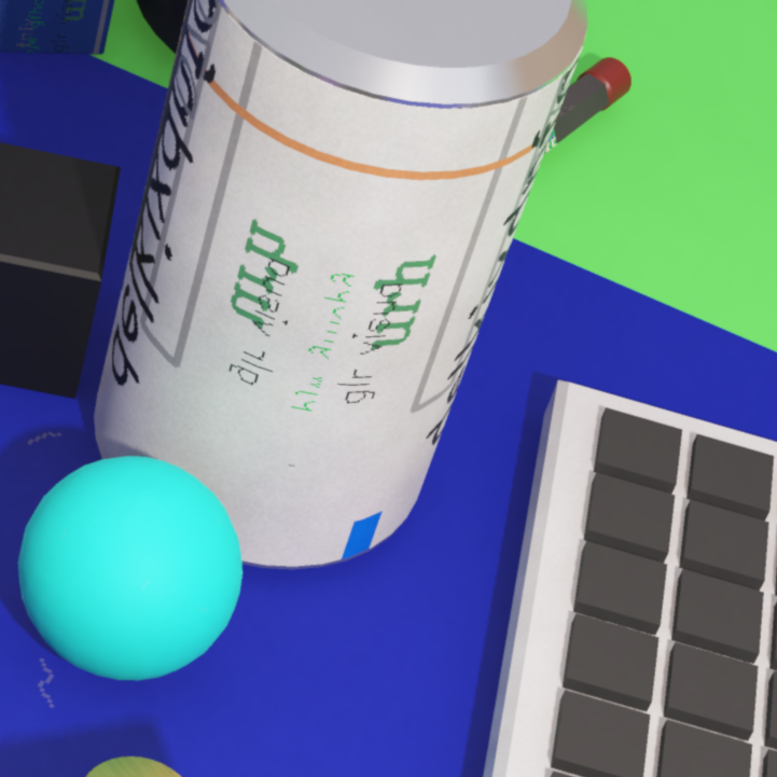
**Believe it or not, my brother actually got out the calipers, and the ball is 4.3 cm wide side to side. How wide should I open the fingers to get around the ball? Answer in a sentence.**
It's 4.3 cm, as stated.

